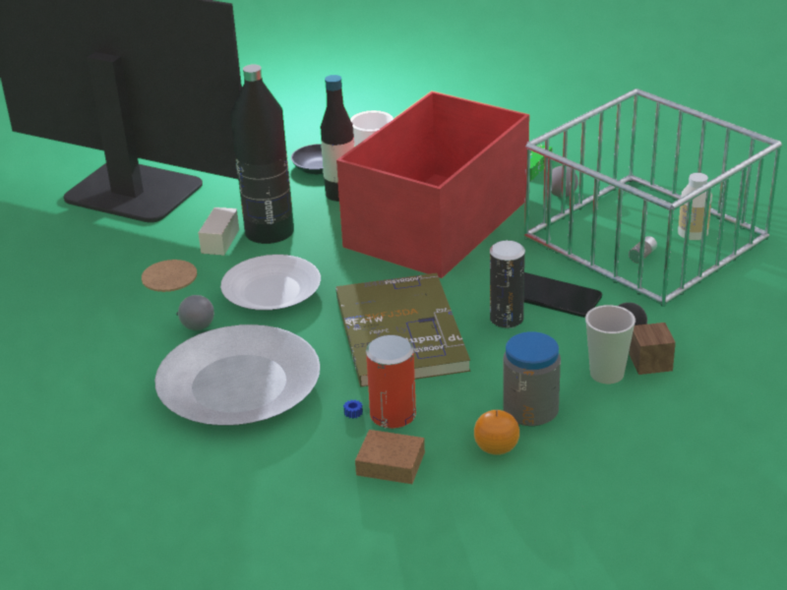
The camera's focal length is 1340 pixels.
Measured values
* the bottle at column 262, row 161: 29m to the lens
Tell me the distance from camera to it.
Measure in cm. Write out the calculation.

29m can't be right, so I'll go by the picture.
Physical size ≈ 31.9 cm
Edges: (251, 65), (272, 243)
Size in pixels = √((272 - 251)² + (243 - 65)²) = 179 px
Depth = focal length × physical size / size in pixels = 1340 × 31.9 / 179 = 238.8 cm
